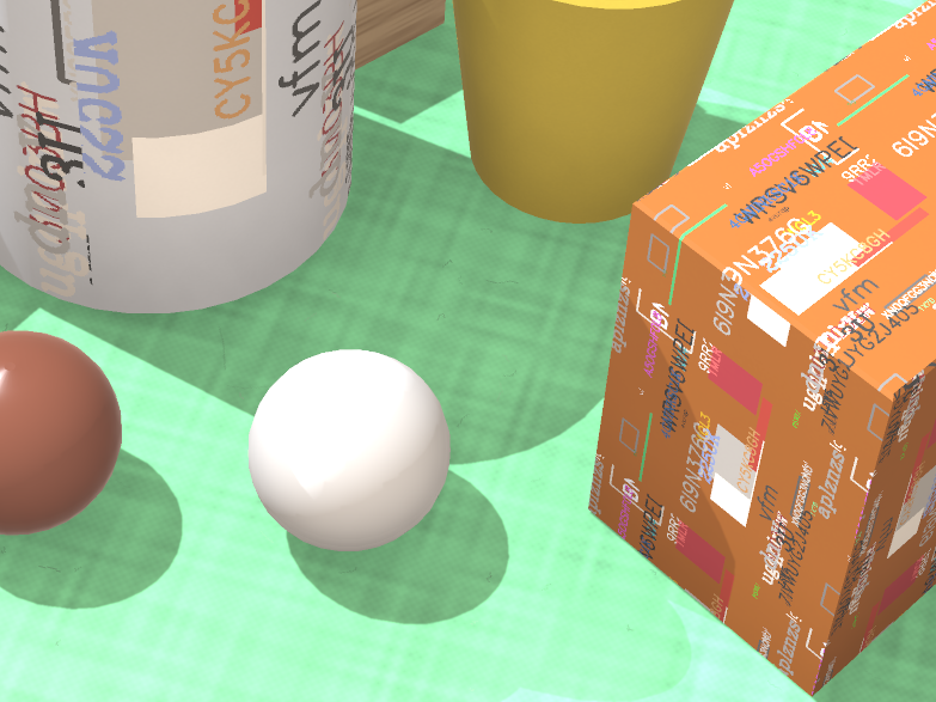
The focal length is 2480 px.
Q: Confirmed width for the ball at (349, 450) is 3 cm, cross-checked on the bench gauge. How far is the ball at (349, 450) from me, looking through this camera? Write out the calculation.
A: Actual size = 3.0 cm, as given
Endpoints: (249, 450), (450, 450)
Apparent size = 450 - 249 = 201 px
Depth = focal length × actual size / apparent size = 2480 × 3.0 / 201 = 37.0 cm
